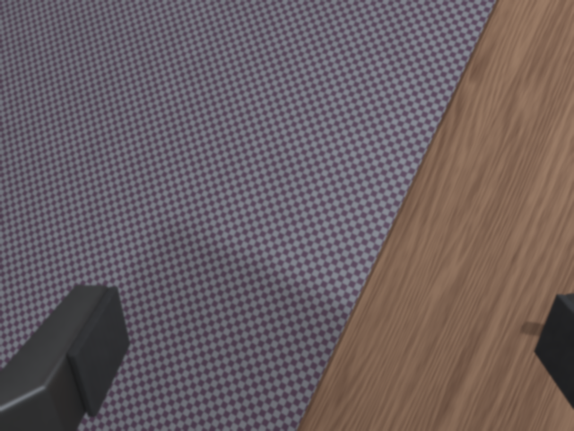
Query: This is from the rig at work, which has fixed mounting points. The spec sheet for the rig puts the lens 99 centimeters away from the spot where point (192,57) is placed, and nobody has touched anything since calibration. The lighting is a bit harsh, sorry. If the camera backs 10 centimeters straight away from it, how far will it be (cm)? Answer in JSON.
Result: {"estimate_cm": 109}
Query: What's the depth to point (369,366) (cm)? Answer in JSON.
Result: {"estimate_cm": 18.7}
